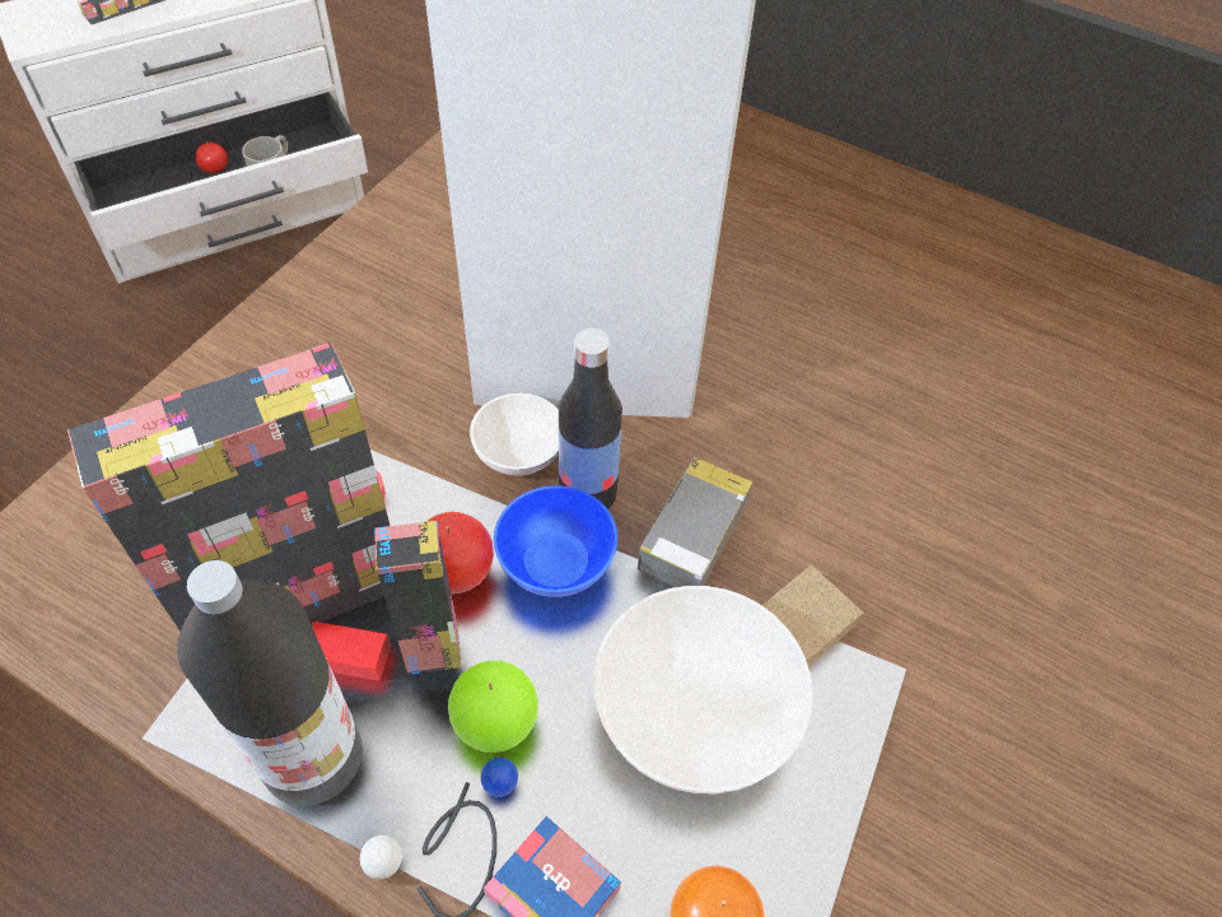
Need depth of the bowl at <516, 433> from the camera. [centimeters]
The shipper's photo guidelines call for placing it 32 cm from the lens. 112 cm.
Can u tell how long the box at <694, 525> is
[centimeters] 13 cm.
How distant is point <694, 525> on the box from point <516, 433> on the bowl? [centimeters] 23 cm.
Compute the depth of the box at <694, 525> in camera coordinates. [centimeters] 101 cm.
